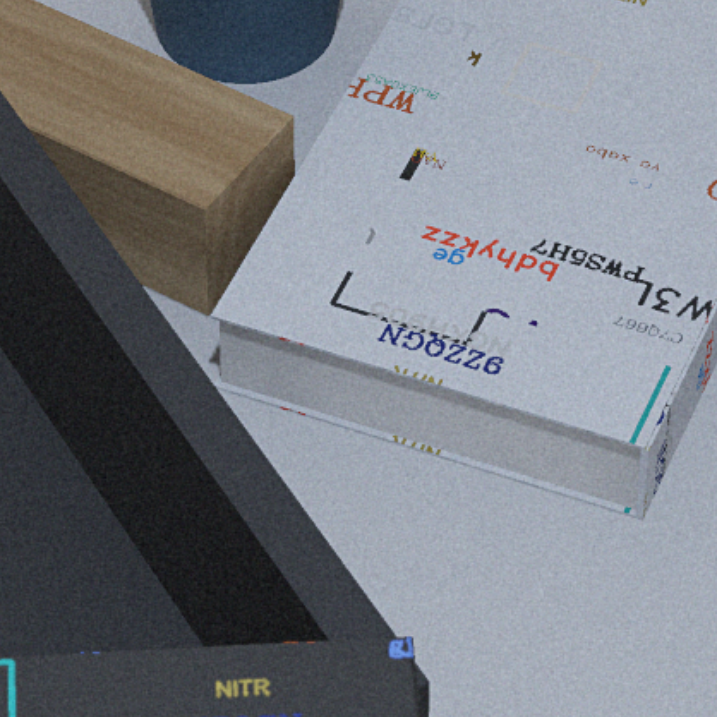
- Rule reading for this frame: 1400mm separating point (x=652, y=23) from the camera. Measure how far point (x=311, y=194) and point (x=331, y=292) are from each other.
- 47mm
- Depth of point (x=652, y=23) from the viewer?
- 1400mm
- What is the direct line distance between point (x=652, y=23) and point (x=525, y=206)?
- 106mm
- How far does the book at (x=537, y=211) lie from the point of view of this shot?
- 1334mm
